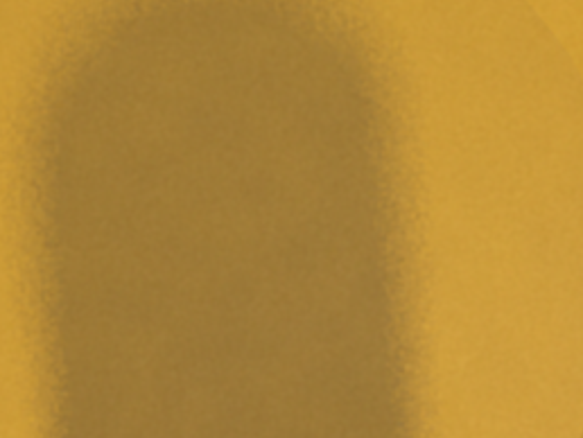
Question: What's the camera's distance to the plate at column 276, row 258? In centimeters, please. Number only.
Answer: 21.6

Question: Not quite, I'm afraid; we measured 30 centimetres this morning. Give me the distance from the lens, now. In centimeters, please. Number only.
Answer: 30

